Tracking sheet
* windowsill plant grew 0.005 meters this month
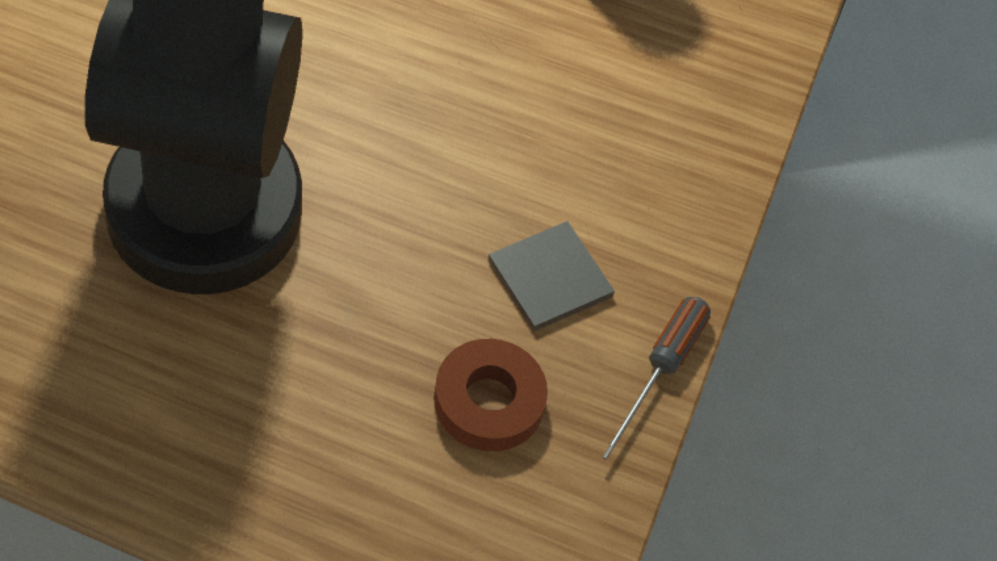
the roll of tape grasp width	0.07 meters
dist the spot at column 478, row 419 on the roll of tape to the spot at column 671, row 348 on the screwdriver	0.137 meters
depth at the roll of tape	1.188 meters
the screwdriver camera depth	1.213 meters
